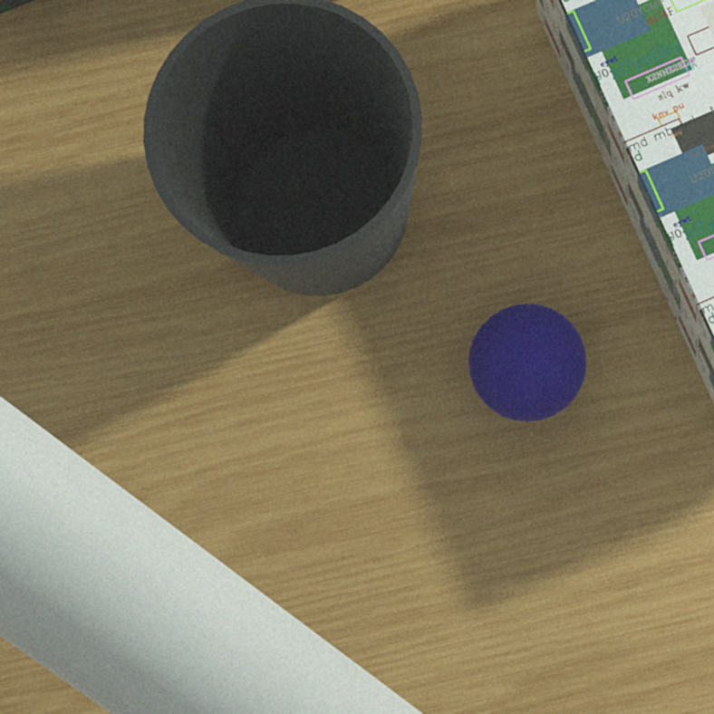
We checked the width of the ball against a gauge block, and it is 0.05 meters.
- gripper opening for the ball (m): 0.05
